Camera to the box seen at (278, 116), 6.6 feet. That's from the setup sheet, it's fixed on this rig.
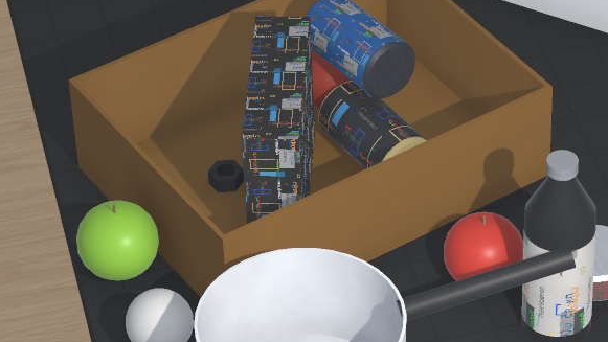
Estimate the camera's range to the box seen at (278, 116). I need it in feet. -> 6.6
